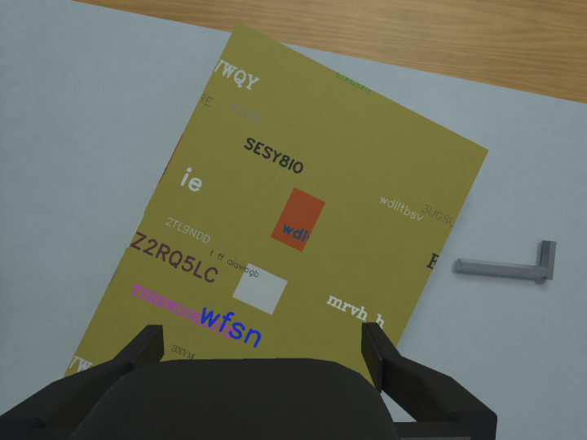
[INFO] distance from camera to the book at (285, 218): 20.2 cm
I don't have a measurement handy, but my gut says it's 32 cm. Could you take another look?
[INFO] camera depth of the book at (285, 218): 20.2 cm
